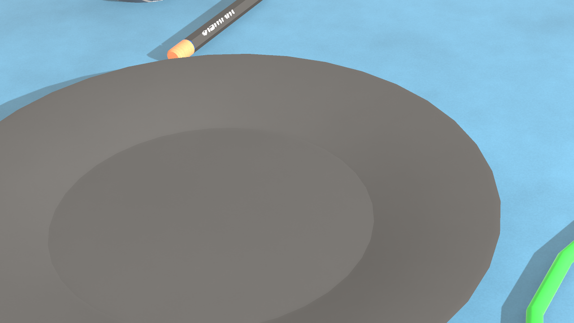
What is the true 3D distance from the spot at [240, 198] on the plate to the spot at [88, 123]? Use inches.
3.6 inches
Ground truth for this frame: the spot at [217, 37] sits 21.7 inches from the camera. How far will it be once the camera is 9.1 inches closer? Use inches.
12.6 inches
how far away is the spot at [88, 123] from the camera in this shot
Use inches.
18.1 inches
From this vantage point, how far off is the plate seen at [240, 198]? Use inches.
16.4 inches
